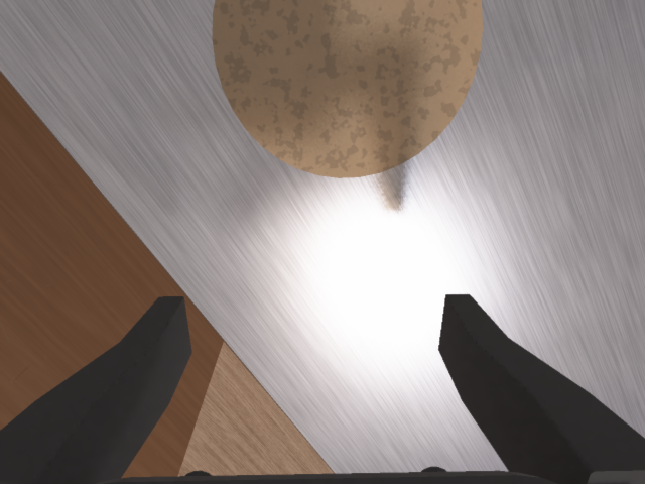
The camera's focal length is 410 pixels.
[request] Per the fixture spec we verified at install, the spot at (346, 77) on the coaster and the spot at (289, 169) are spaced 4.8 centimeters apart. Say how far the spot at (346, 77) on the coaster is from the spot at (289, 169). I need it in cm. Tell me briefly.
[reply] 4.8 centimeters
